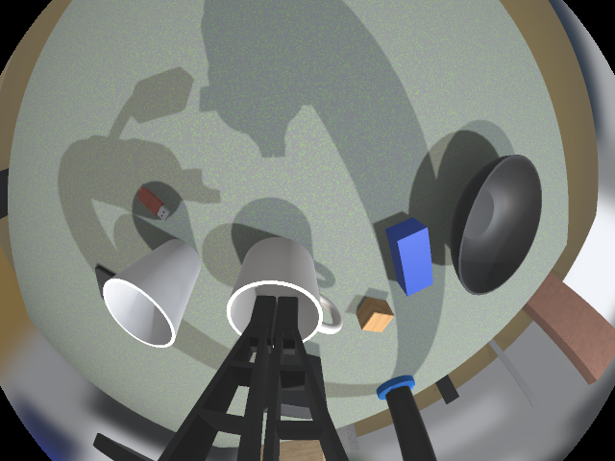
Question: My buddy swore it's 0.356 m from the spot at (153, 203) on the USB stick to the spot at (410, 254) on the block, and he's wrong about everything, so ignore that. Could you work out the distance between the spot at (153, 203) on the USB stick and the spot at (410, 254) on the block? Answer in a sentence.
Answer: A string stretched from the spot at (153, 203) on the USB stick to the spot at (410, 254) on the block would measure 0.271 m.

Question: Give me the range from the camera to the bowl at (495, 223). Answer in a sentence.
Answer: The depth at the bowl at (495, 223) is 0.222 m.

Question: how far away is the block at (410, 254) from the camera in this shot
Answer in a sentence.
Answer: Along the camera's viewing axis, the block at (410, 254) is 0.198 m out.

